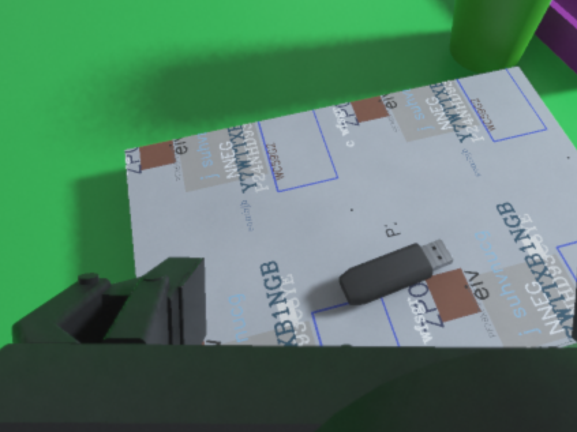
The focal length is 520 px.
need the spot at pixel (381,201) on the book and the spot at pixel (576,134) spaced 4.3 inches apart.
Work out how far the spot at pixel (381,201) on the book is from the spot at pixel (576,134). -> 5.3 inches
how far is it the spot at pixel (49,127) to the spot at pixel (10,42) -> 3.6 inches
